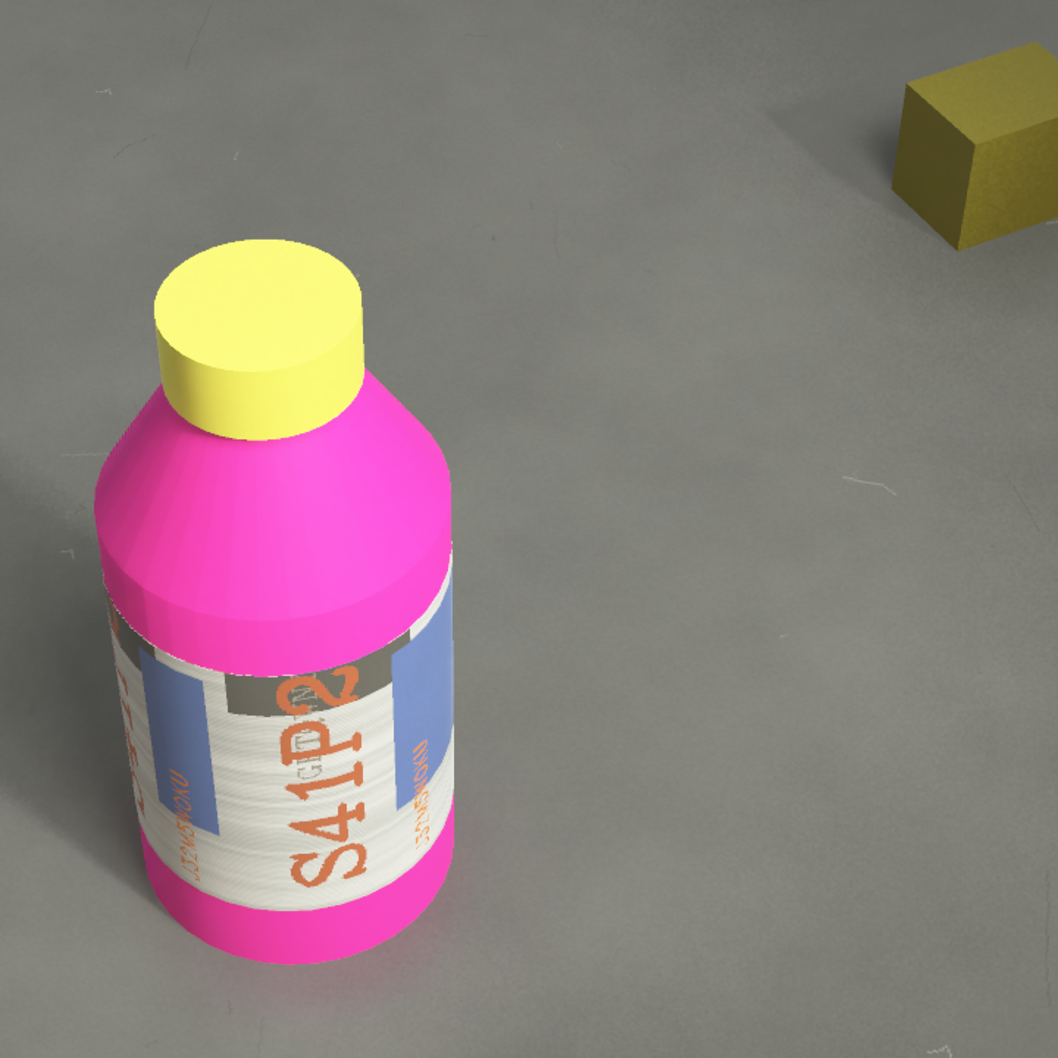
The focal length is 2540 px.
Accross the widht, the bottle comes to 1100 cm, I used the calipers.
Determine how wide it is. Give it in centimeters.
1100 cm can't be right. It looks like about 5.3 cm.

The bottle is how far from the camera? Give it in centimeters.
approx. 37.3 cm

